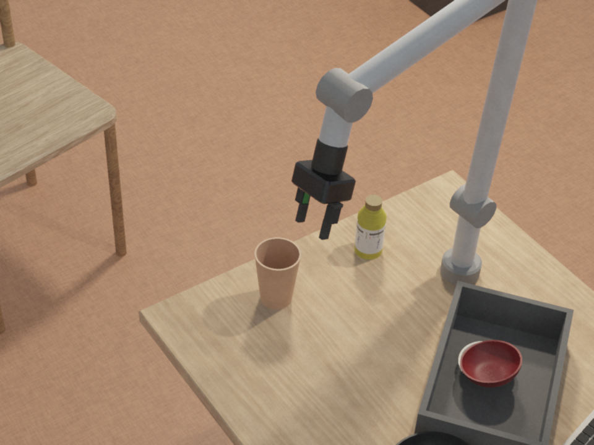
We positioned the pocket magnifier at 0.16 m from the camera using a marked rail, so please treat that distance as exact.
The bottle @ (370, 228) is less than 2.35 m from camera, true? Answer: yes
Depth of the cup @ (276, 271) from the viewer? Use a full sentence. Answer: The camera is separated from the cup @ (276, 271) by 1.91 m.
